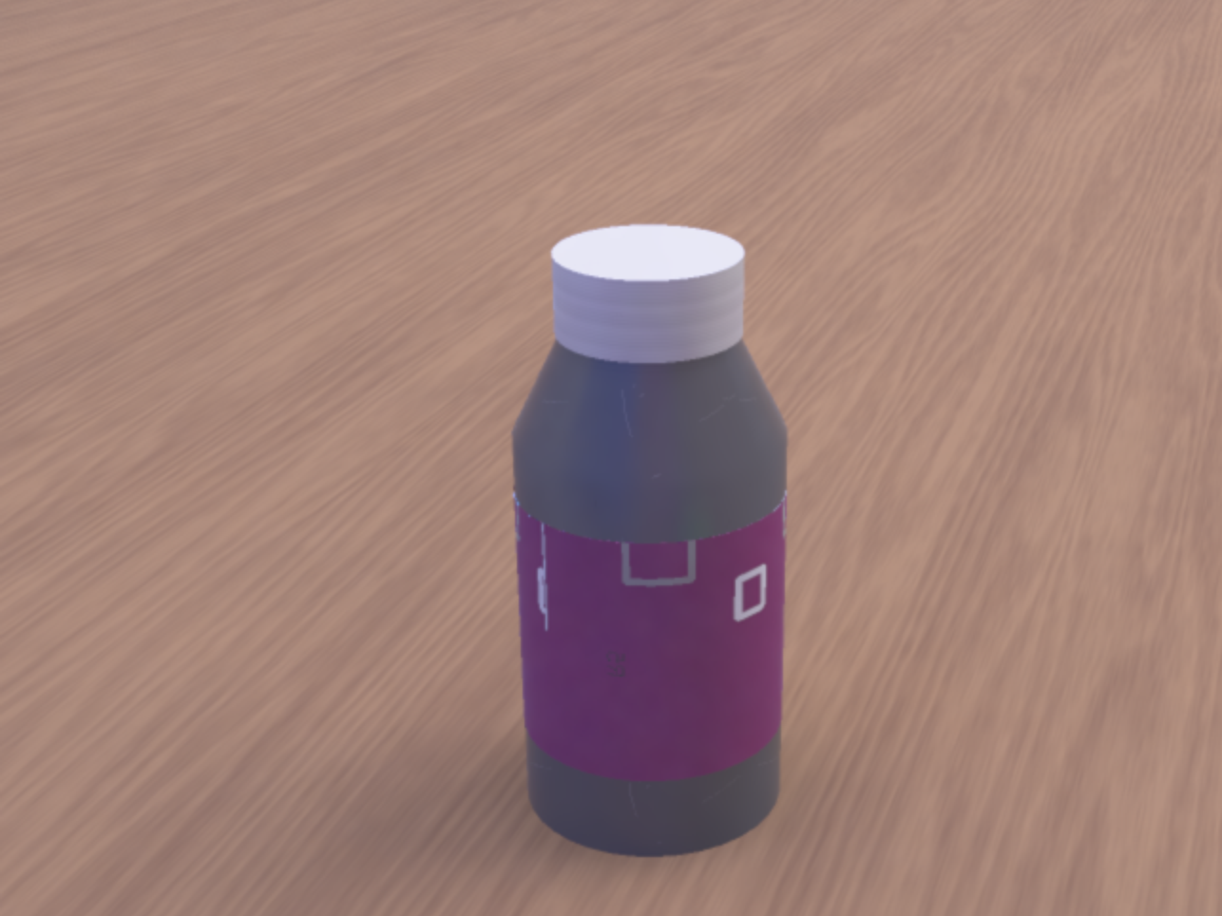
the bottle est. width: 0.04 m
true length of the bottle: 0.1 m
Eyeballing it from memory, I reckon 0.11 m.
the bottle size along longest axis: 0.1 m
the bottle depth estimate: 0.28 m
